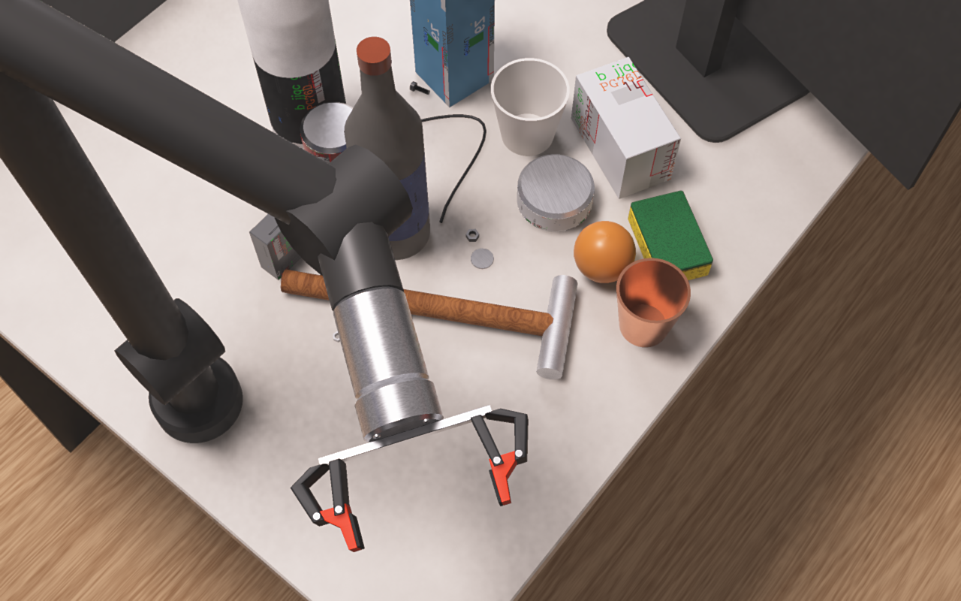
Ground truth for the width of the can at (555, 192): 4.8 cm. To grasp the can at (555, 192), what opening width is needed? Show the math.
Real size = 4.8 cm (your figure)
Answer: 4.8 cm
